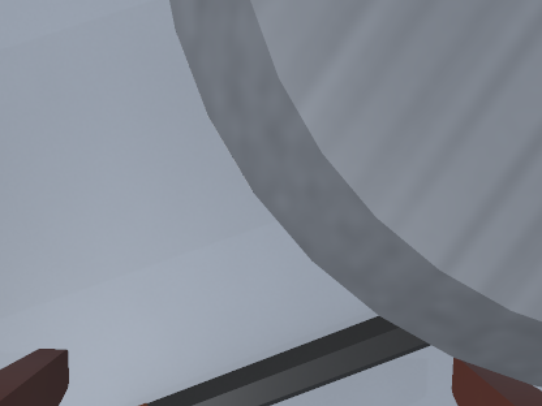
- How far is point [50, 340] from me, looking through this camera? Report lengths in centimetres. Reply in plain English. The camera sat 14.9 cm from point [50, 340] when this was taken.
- 14.9 cm, as you mentioned.
